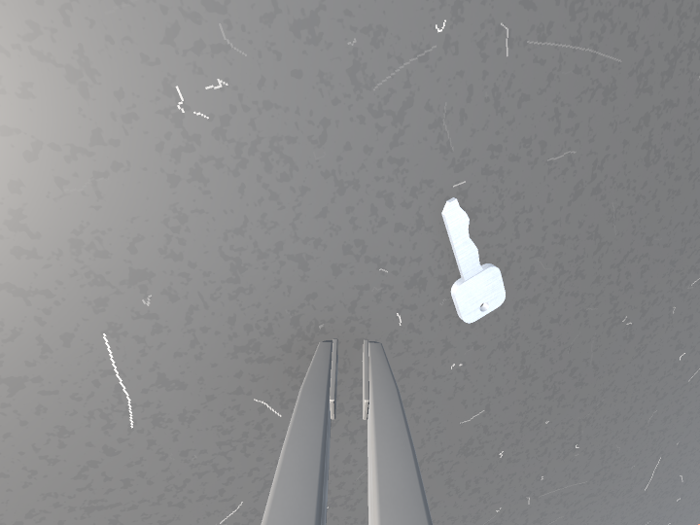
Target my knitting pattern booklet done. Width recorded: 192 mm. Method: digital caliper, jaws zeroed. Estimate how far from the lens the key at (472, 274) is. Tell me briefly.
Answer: Somewhere near 137 mm.
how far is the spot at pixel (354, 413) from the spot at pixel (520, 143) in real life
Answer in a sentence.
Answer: It comes to 111 mm.
